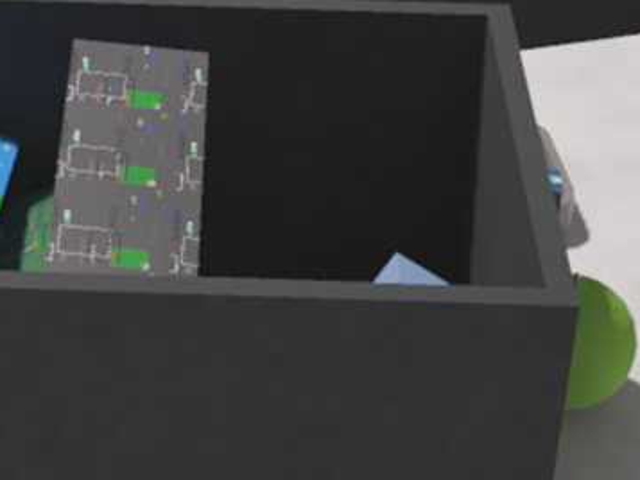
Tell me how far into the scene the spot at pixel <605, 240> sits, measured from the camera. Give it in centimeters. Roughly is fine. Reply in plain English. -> 136 cm.
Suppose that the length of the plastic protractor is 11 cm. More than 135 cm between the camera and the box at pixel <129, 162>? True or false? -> False.
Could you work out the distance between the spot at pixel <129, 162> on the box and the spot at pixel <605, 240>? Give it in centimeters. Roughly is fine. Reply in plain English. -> Estimated: 45 cm.
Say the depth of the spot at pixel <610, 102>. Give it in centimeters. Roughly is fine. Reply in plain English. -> I'd say 152 cm.
